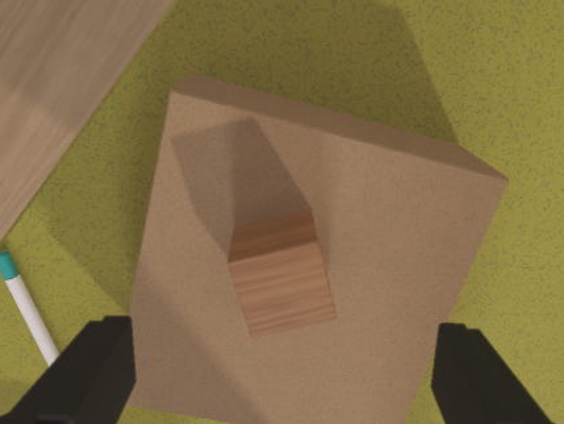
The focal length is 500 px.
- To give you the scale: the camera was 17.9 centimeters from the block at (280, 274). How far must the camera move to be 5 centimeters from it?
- 12.9 centimeters
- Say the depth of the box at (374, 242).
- approx. 21.2 centimeters
